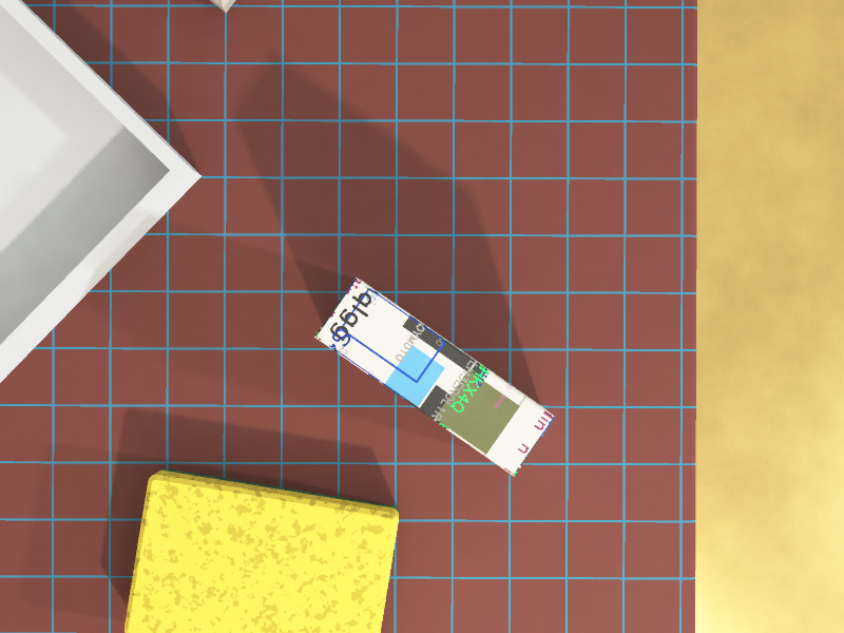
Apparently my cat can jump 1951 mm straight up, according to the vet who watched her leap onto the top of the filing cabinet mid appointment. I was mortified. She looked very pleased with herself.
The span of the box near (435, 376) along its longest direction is 90 mm.
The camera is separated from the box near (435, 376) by 570 mm.
